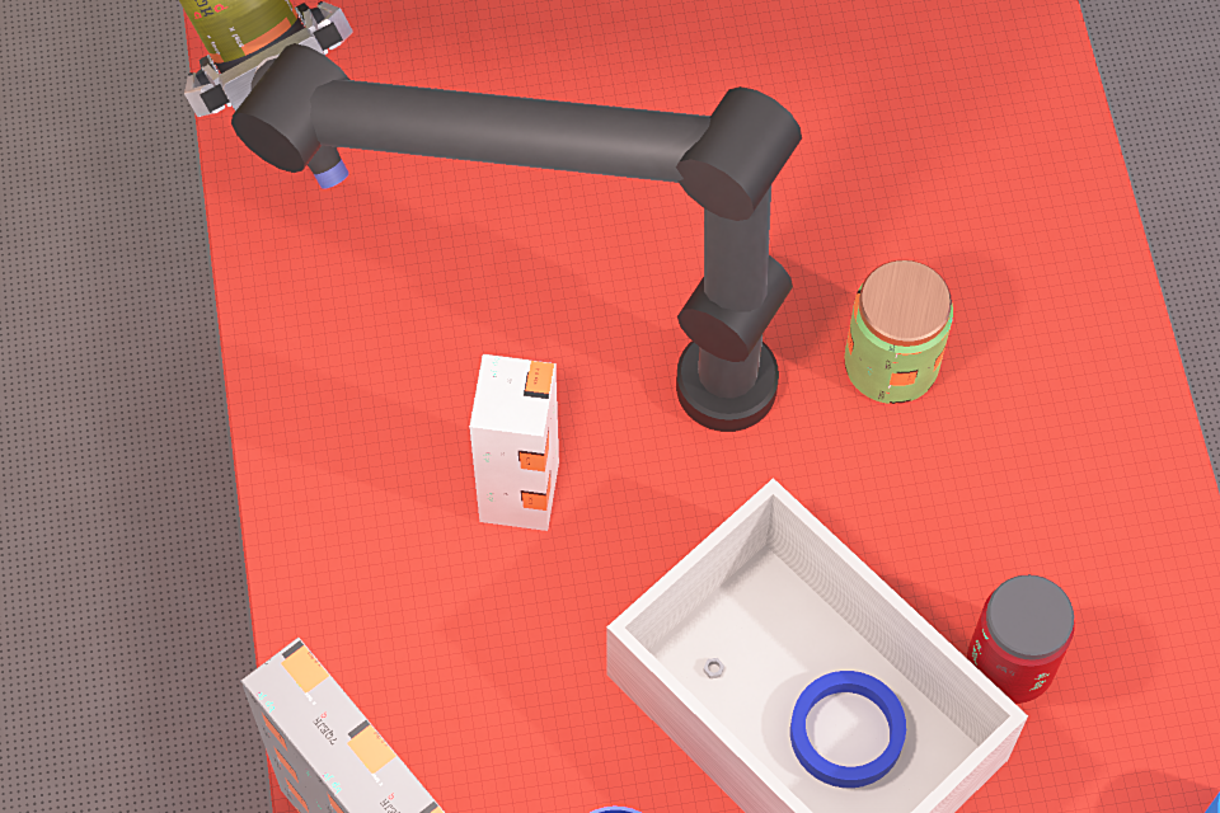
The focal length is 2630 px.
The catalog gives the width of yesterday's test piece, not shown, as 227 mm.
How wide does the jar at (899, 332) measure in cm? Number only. 9
